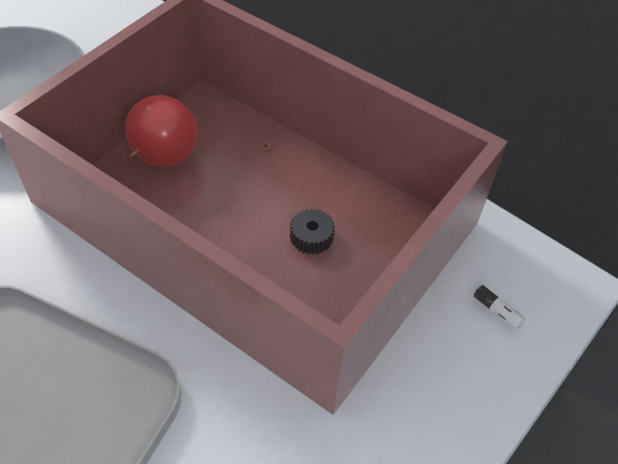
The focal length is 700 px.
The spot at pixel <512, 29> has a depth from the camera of 987 millimeters.
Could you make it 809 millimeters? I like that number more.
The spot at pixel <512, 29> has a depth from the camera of 987 millimeters.
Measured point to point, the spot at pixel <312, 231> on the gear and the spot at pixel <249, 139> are 158 millimeters apart.
